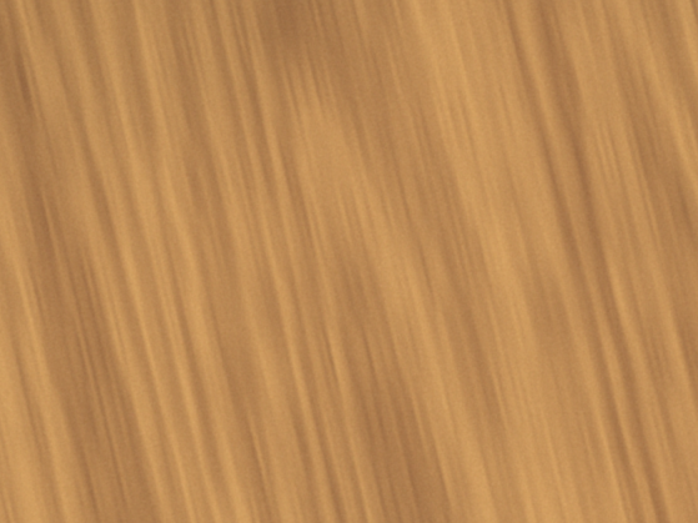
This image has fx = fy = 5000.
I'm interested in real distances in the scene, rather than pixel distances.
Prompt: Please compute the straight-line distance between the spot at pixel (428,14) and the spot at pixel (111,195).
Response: Somewhere around 0.1 m.

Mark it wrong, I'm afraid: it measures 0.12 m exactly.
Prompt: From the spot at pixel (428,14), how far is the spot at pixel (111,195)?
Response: I'll go with the given 0.12 m.

